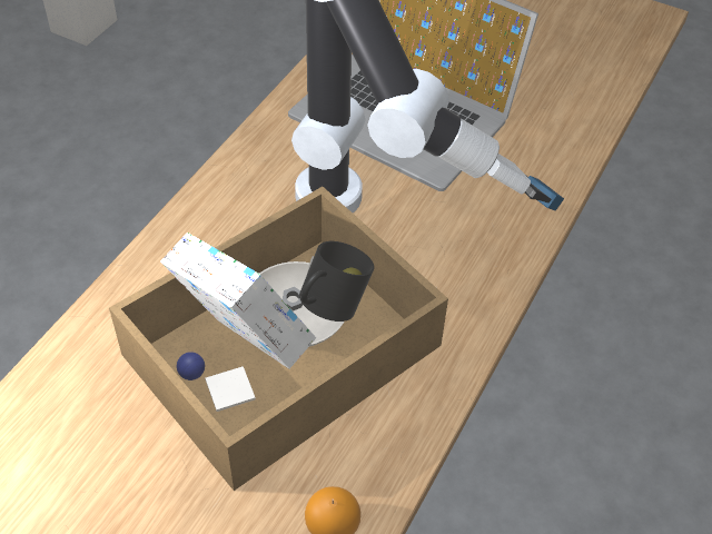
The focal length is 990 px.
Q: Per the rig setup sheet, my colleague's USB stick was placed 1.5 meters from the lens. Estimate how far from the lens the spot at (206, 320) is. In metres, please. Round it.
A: 1.6 meters.
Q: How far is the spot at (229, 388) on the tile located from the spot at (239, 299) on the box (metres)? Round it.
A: 0.2 meters.
